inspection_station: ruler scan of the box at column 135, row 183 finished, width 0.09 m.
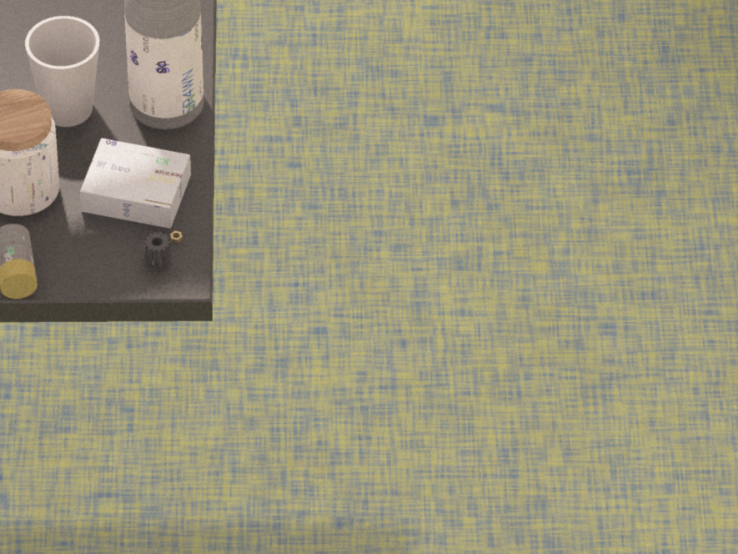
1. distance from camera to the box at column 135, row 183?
3.59 m
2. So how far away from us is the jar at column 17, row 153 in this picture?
3.54 m
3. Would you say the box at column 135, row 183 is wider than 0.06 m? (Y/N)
Y
